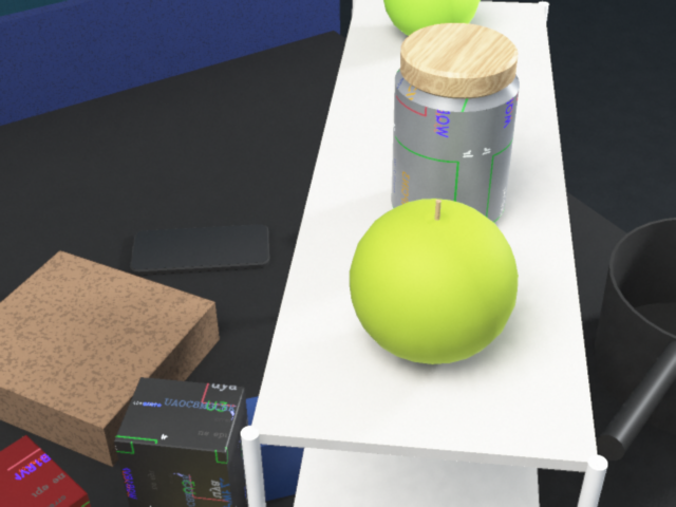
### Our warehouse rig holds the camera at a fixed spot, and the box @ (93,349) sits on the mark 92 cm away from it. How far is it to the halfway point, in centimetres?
46 cm

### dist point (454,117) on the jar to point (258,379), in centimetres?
52 cm

